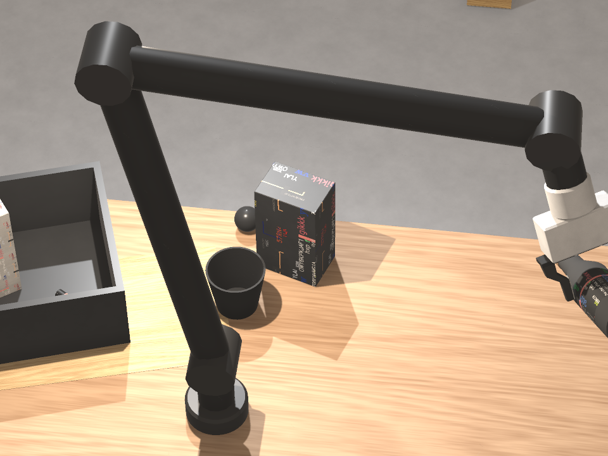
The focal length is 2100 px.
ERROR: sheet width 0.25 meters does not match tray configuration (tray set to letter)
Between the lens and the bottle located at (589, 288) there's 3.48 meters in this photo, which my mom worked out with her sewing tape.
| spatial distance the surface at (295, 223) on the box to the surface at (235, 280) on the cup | 0.19 meters |
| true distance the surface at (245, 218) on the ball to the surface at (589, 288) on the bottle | 0.93 meters |
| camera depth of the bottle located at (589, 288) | 3.48 meters |
